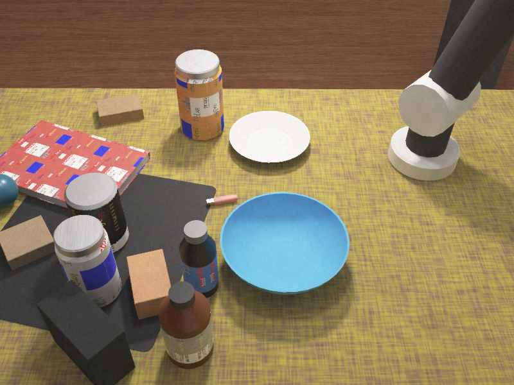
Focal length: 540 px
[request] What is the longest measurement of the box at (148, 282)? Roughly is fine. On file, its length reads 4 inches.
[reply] 4 inches
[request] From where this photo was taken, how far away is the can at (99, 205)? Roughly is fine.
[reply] 34 inches
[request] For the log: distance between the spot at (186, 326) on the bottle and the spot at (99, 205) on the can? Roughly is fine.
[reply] 10 inches
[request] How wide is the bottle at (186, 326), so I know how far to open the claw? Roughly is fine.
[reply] 3 inches
